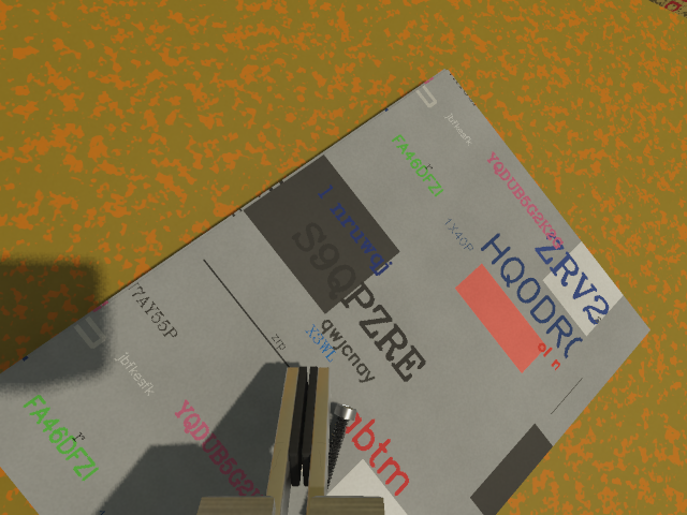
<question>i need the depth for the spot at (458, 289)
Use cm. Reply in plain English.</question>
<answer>The camera sees the spot at (458, 289) at a depth of 15.1 cm.</answer>
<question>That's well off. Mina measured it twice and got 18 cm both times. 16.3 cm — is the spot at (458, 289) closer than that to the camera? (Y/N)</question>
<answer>N</answer>
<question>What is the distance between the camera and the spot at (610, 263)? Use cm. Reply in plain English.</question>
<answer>The range from the camera to the spot at (610, 263) is 21.8 cm.</answer>
